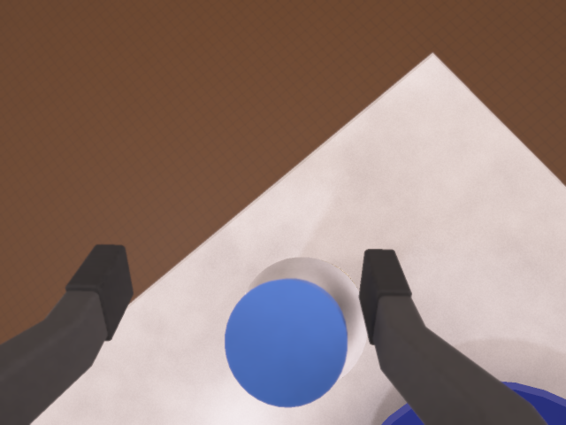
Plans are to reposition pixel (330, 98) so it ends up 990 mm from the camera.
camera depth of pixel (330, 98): 1186 mm
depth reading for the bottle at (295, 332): 104 mm
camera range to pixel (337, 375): 102 mm
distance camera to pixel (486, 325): 224 mm
